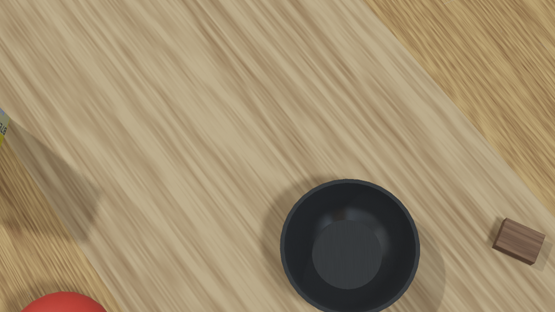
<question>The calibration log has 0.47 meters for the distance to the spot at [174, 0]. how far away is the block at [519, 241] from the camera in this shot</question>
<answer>0.416 meters.</answer>
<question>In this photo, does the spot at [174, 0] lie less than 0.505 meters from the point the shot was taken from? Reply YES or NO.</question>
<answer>YES.</answer>
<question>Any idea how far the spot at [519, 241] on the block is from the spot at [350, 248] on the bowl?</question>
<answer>0.088 meters.</answer>
